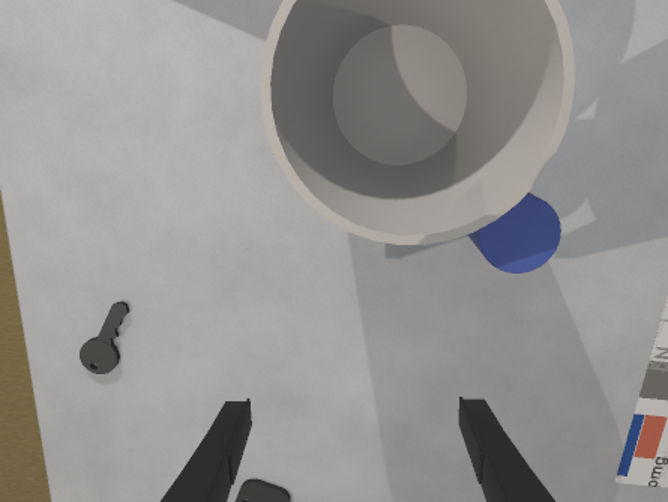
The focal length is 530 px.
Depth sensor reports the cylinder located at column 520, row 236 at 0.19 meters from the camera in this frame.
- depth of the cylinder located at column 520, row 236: 0.19 meters
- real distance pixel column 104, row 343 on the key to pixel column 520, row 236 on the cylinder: 0.196 meters
